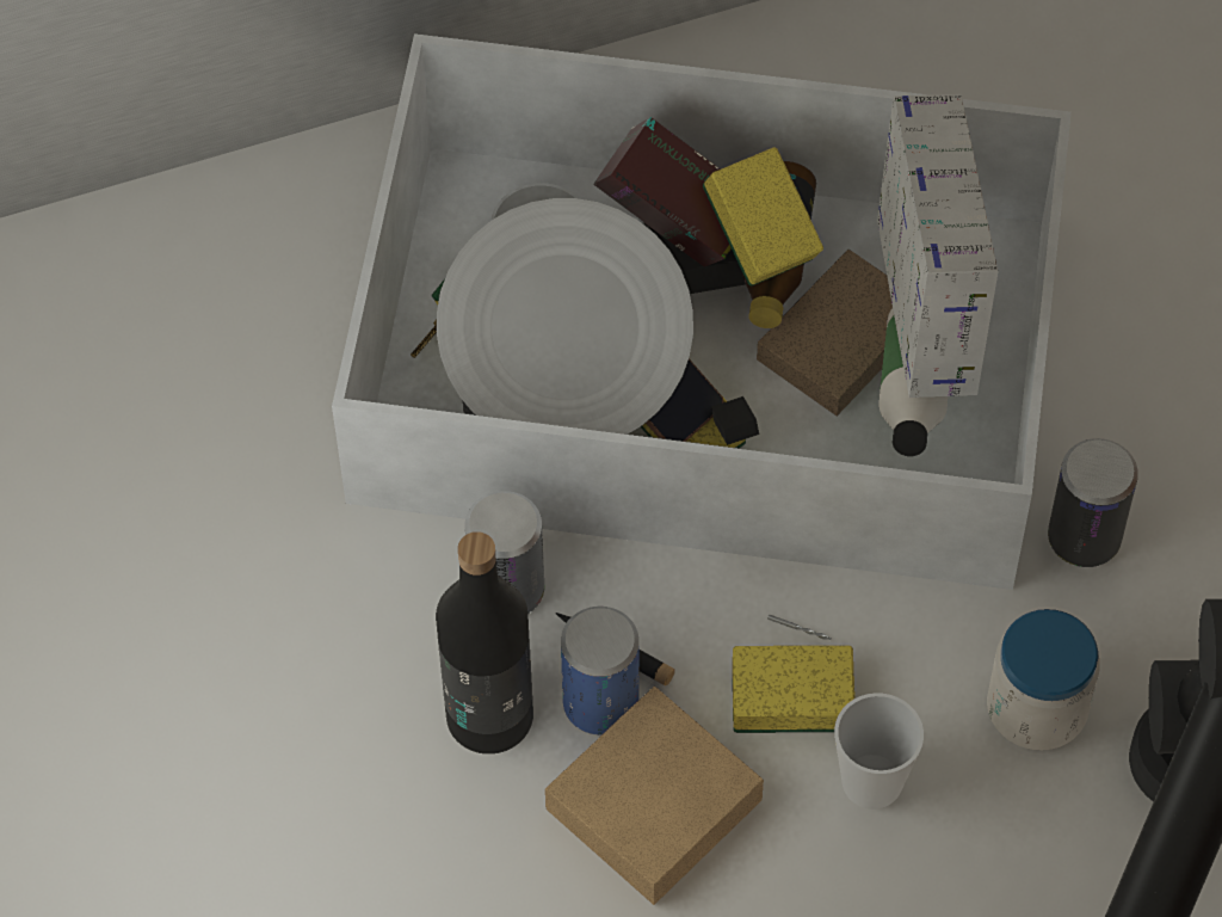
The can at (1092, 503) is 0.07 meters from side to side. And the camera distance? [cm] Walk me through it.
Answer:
True size: about 7.0 cm (given)
Opposite edges: (1055, 493), (1128, 512)
Size in the image = sqrt((1128 - 1055)^2 + (512 - 493)^2) = 75 px
Focal length: about 3490 px
Distance from the camera = focal length * true size / size in the image = 3490 * 7.0 / 75 = 325.7 cm
